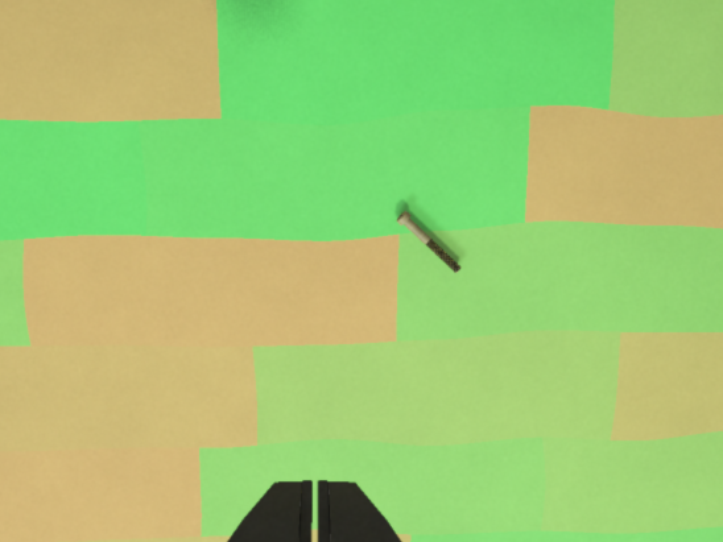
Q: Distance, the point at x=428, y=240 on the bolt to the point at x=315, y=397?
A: Roughly 2.7 inches in a straight line.
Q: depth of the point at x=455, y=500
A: The point at x=455, y=500 sits about 8.8 inches away.
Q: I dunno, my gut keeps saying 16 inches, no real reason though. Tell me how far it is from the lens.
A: The camera is 8.8 inches from the point at x=455, y=500.
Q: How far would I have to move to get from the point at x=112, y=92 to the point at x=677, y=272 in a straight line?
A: About 7.8 inches apart.
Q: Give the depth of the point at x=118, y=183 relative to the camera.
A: Close to 7.4 inches.
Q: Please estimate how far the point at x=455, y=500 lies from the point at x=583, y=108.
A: roughly 5.7 inches
